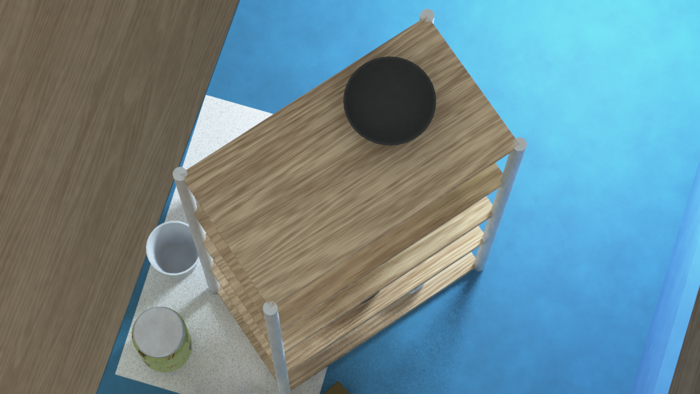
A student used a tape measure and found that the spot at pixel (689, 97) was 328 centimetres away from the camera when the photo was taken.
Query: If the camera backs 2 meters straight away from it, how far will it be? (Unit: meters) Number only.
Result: 5.28
